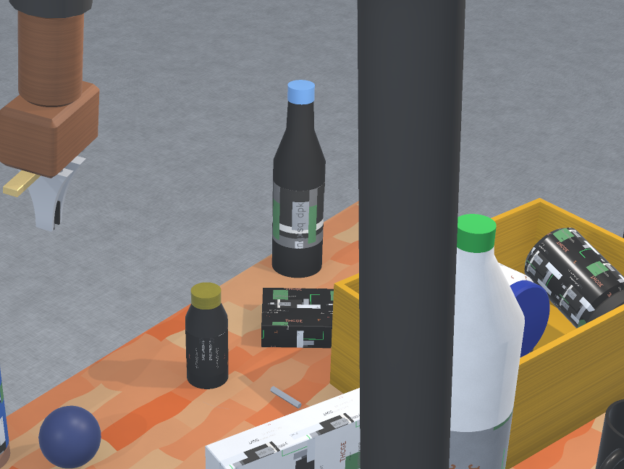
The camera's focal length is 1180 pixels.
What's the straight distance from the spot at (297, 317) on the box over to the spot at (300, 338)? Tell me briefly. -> Around 2.2 cm.
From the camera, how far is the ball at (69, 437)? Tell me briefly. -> Roughly 104.7 cm from the viewpoint.
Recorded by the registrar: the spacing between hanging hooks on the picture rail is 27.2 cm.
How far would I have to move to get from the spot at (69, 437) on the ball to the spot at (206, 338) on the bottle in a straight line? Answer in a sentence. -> It comes to 17.8 cm.
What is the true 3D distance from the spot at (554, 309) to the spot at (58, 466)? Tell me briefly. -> Approximately 58.5 cm.
